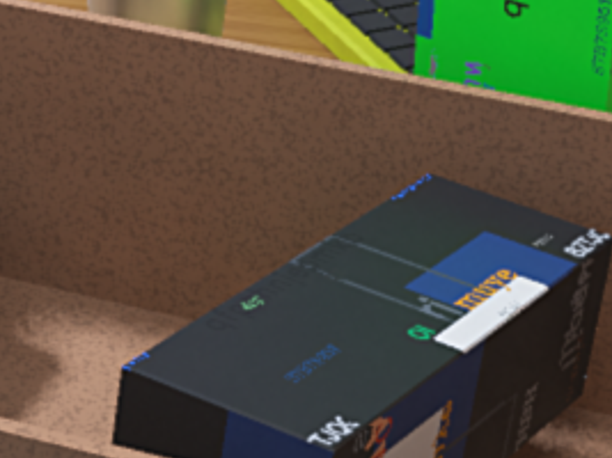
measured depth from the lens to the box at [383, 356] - 842 millimetres
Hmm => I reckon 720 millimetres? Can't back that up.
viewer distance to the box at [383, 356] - 842 millimetres
